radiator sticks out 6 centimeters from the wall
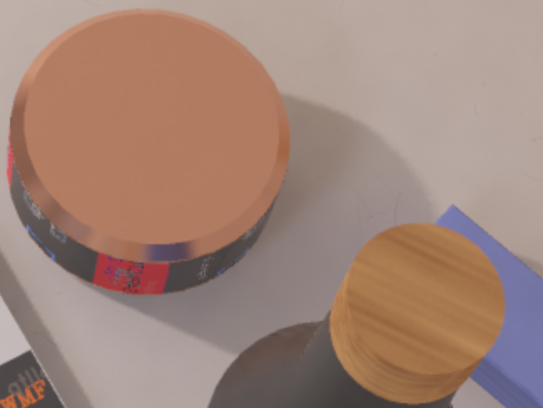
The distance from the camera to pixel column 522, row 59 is 66 centimeters.
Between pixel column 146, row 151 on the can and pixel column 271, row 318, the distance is 7 centimeters.
